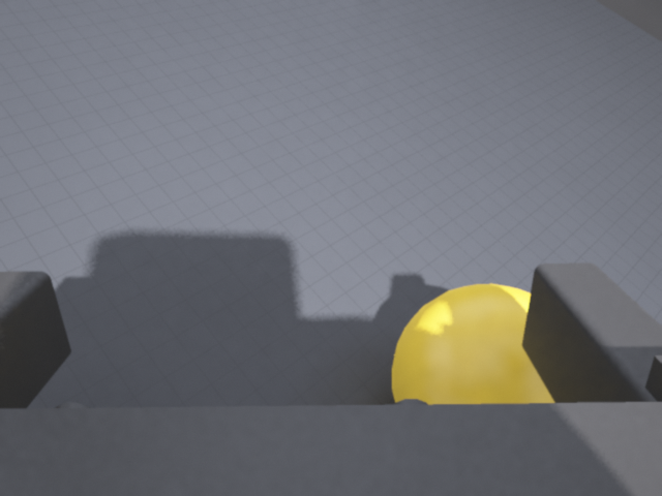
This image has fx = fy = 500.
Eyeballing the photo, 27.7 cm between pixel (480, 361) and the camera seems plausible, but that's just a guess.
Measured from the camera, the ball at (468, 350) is 12.5 cm away.
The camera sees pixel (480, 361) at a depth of 12.3 cm.
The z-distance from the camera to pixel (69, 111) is 21 cm.
